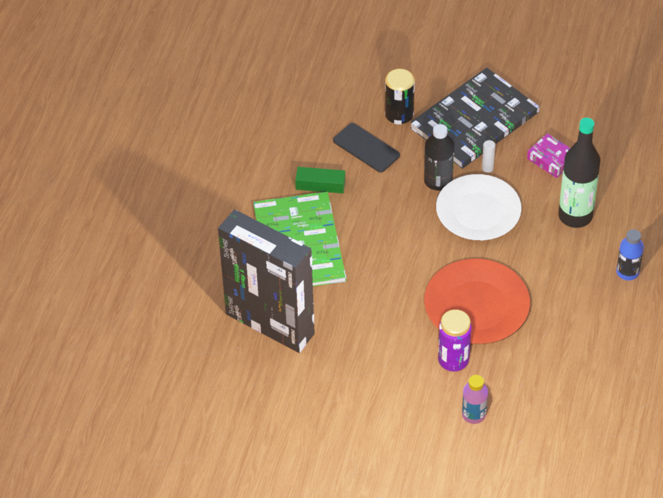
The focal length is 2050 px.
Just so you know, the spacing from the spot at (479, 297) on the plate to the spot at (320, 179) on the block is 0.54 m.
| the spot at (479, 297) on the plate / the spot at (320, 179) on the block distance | 0.54 m |
